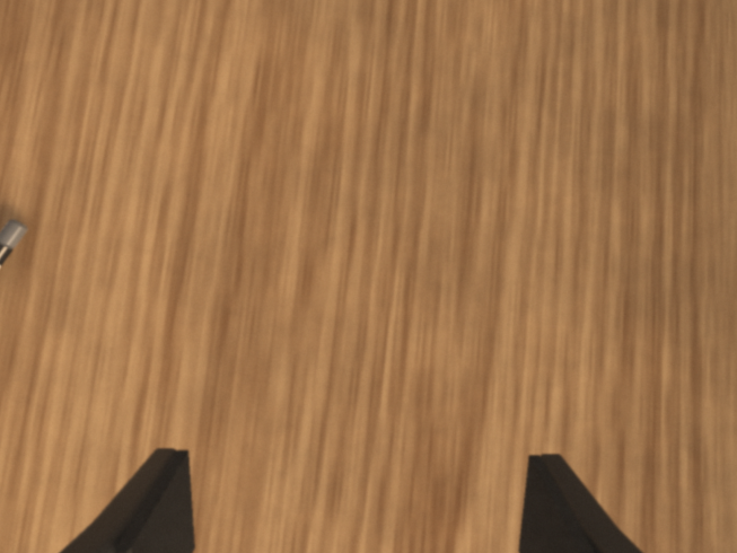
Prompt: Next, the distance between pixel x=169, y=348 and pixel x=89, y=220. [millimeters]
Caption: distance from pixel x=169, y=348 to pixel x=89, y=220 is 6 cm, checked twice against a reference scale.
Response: 60

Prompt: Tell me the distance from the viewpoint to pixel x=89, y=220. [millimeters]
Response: 202

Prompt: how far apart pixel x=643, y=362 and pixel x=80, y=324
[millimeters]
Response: 231

